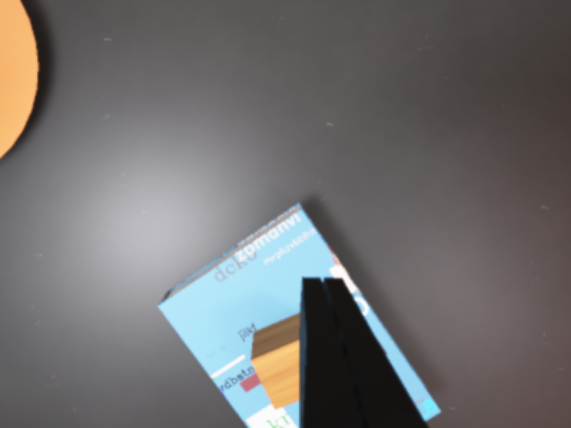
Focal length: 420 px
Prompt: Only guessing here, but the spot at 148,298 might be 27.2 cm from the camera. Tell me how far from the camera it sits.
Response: 33.5 cm

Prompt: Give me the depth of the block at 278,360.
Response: 27.7 cm

